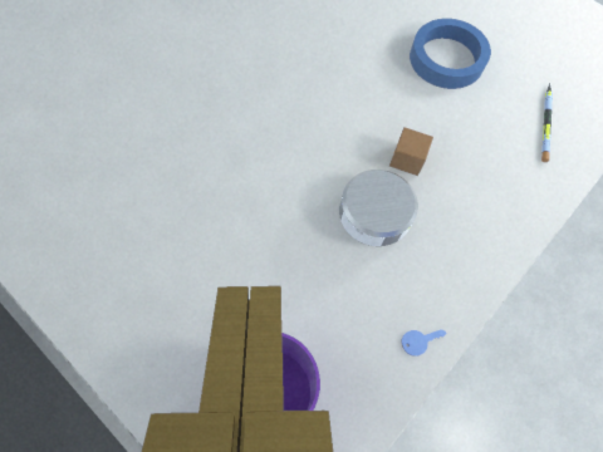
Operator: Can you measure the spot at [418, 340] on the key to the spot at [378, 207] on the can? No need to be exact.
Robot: approximately 15 centimeters
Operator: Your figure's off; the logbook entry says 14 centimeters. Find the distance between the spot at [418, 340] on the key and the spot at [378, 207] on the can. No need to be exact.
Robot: 14 centimeters
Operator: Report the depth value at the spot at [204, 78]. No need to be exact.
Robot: approximately 62 centimeters
